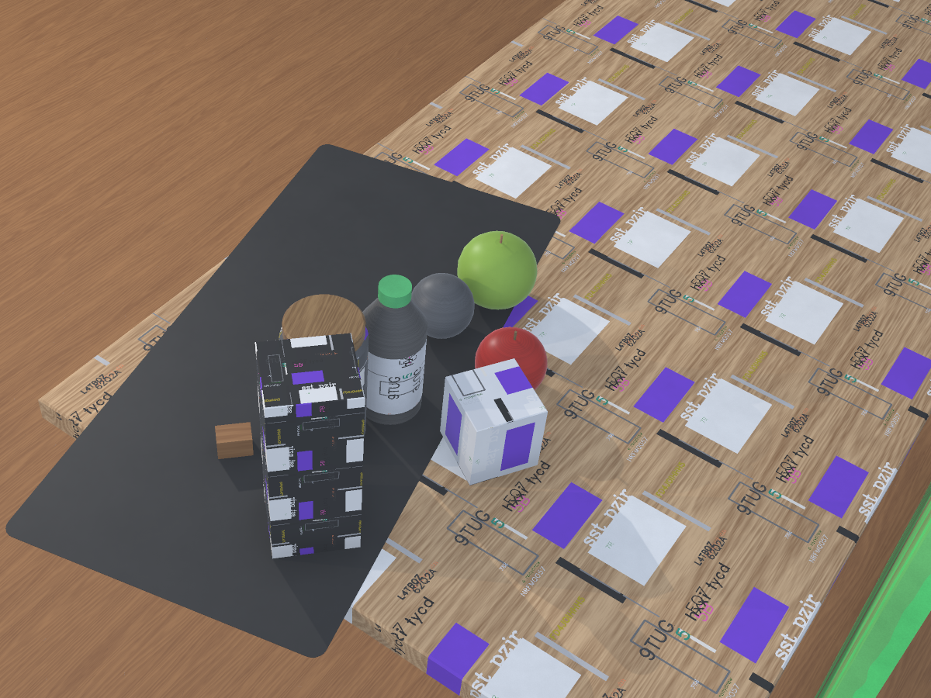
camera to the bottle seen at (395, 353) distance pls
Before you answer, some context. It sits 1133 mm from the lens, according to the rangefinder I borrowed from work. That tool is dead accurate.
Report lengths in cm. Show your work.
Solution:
Depth: about 113.3 cm (from the question)
There's nothing to calculate: the depth is 113.3 cm.
